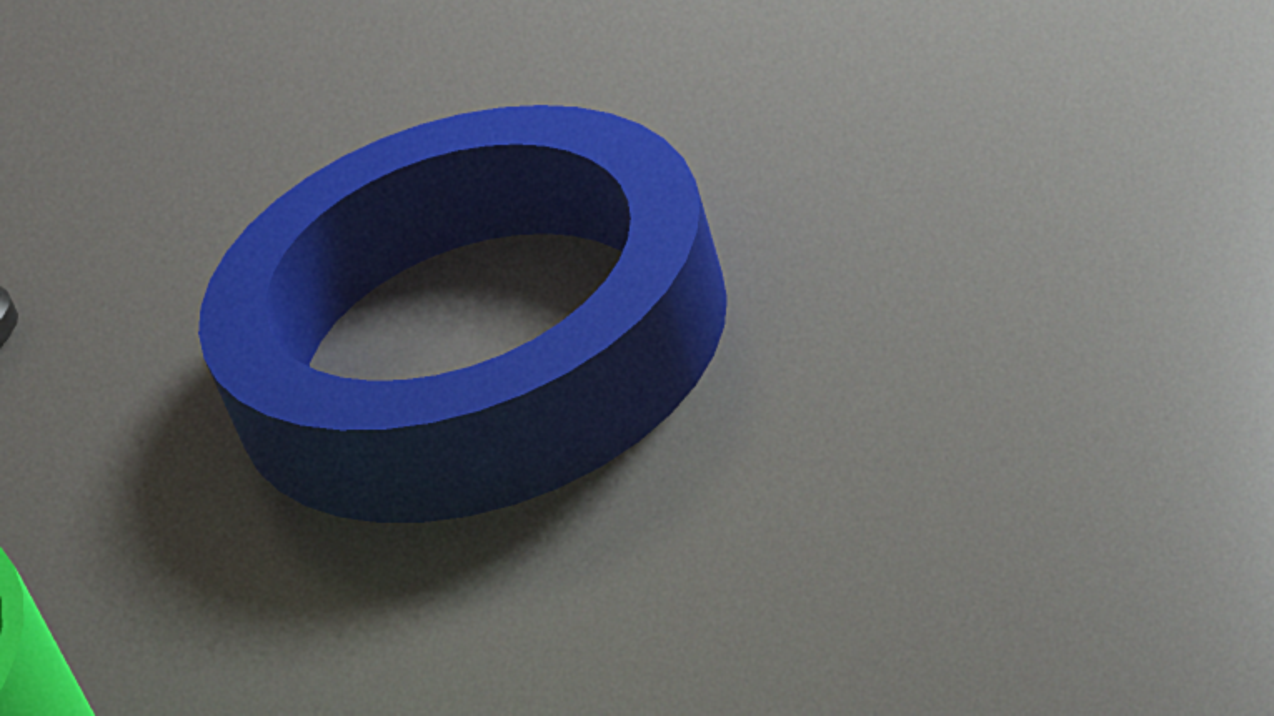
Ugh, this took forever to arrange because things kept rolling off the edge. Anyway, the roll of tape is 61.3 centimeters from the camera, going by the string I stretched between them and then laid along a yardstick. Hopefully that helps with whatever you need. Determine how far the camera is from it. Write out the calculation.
Depth ≈ 61.3 cm (given)
No estimate is needed, so the answer is 61.3 cm.
